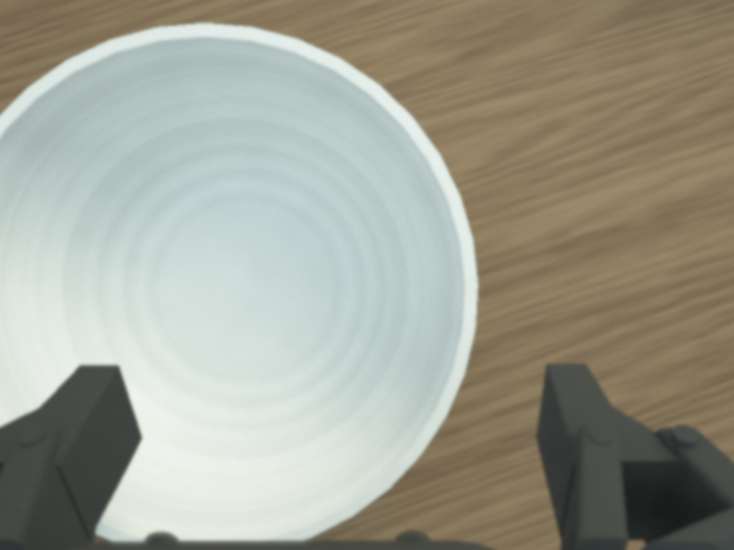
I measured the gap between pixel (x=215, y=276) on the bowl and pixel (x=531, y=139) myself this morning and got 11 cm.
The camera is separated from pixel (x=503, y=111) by 19.8 cm.
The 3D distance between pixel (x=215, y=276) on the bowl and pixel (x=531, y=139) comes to 11 cm.
